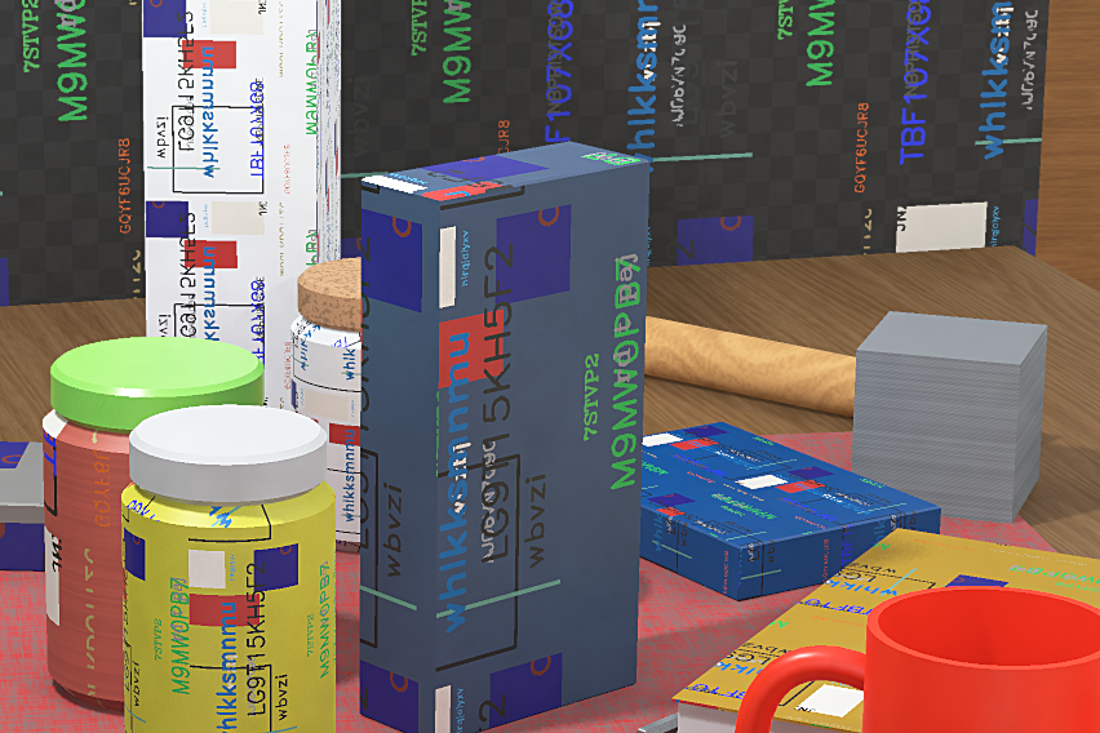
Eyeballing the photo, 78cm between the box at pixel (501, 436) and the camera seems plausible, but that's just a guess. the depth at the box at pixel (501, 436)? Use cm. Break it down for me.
True size ≈ 18.4 cm
Opposite edges: (500, 725), (505, 153)
Apparent size = sqrt((505 - 500)^2 + (725 - 153)^2) = 572 px
Focal length ≈ 3830 px
Depth = focal length * true size / apparent size = 3830 * 18.4 / 572 = 123.2 cm
